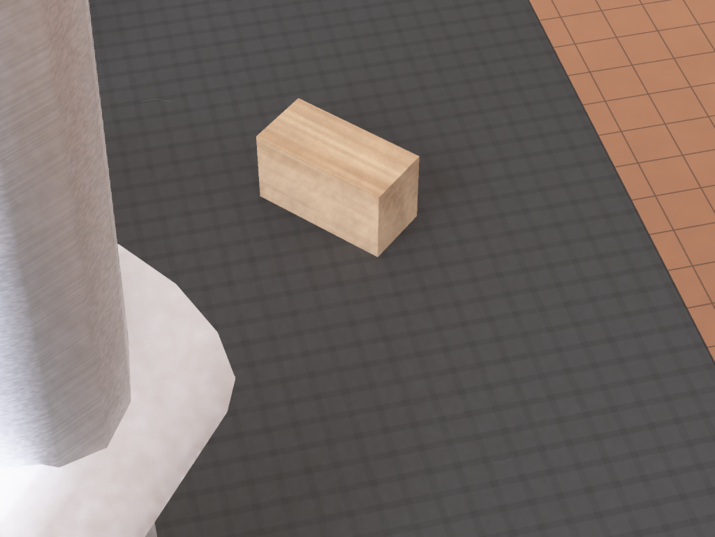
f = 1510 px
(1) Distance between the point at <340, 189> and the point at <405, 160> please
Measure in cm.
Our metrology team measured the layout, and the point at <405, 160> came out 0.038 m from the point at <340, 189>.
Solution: 3.8
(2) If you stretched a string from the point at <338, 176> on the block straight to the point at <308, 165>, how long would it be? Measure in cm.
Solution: 1.9
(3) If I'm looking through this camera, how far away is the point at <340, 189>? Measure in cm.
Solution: 80.1
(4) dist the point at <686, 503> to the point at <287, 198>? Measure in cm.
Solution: 27.4
